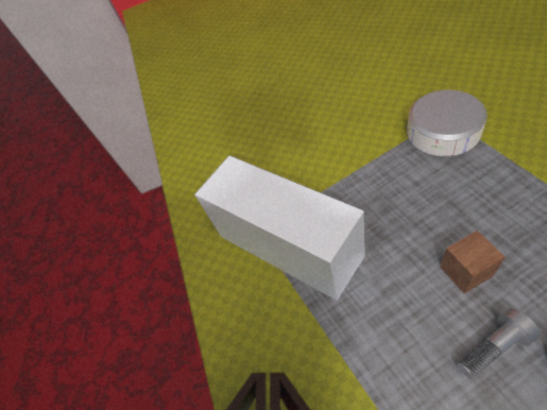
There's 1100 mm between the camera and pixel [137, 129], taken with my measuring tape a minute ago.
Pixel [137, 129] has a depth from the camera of 1100 mm.
